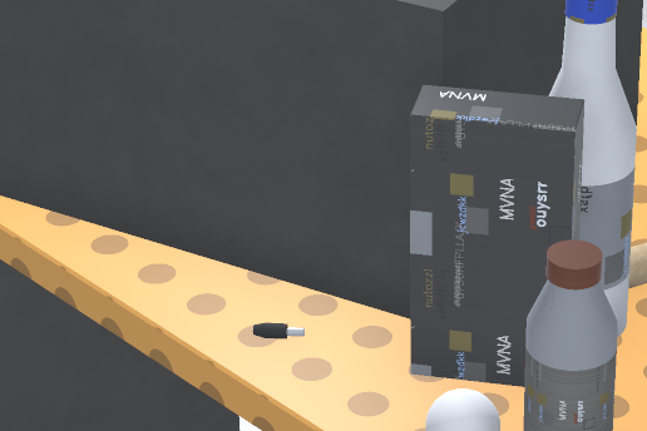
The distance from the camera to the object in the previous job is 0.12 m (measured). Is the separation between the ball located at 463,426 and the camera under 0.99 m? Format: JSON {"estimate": false}
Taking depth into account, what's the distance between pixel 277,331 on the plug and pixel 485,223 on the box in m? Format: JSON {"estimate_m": 0.17}
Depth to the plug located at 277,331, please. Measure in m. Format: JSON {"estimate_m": 1.42}
